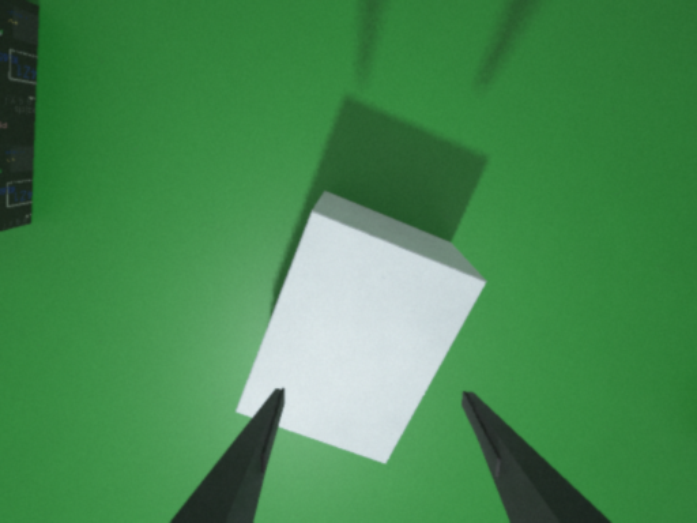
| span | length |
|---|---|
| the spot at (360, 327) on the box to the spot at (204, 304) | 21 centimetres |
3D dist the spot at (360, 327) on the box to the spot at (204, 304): 21 centimetres
